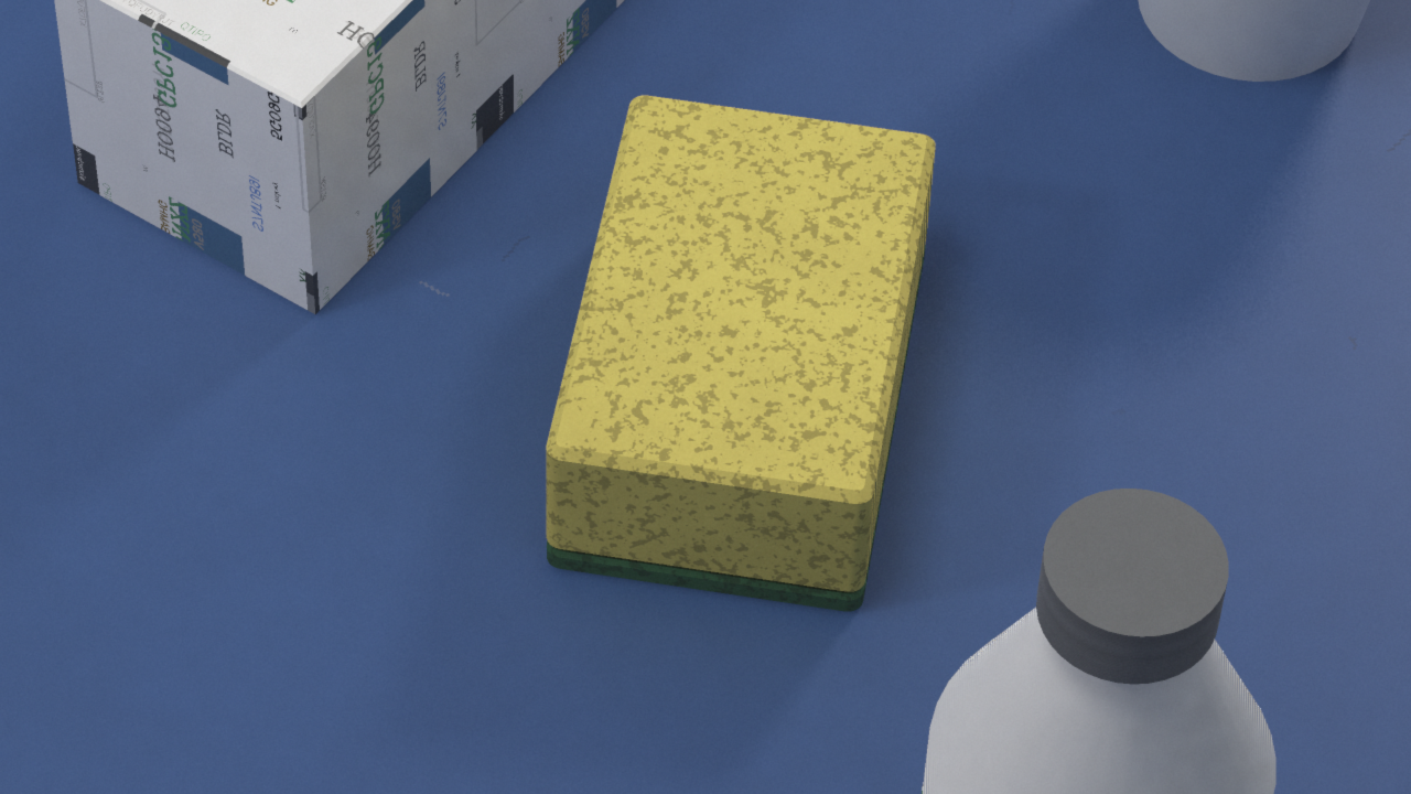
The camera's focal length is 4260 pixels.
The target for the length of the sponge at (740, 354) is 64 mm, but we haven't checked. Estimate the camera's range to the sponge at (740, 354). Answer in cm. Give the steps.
Actual size ≈ 11.0 cm
Edge pixels: (693, 588), (777, 114)
Size in the image = √((777 − 693)² + (588 − 114)²) = 481 px
Depth = focal length × actual size / size in the image = 4260 × 11.0 / 481 = 97.4 cm
